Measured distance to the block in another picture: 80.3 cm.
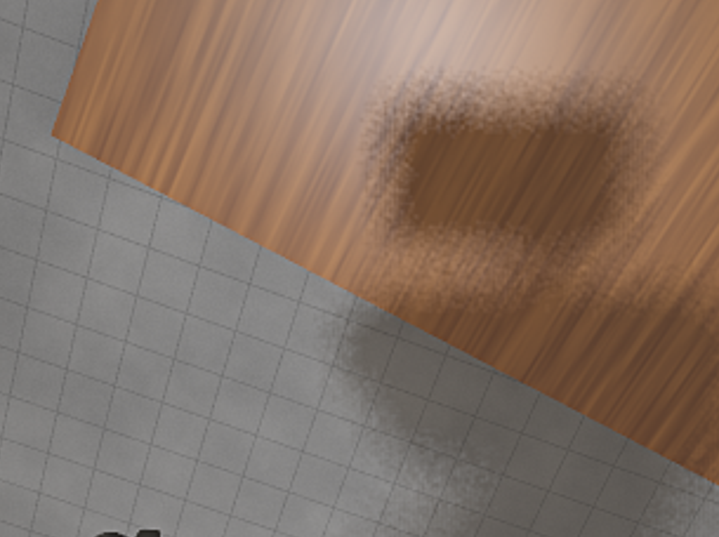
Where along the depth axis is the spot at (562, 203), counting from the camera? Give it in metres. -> 0.277 meters
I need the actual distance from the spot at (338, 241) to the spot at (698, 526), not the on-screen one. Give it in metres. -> 0.182 meters
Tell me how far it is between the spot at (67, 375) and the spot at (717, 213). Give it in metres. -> 0.25 meters
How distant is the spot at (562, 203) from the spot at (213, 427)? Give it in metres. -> 0.159 meters
